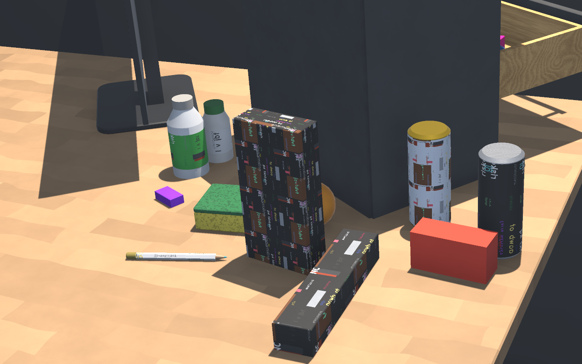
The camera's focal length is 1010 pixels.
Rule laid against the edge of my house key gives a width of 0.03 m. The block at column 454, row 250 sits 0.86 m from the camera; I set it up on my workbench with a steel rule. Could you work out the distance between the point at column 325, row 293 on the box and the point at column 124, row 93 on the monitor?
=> About 0.585 m
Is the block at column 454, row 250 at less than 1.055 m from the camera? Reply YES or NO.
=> YES
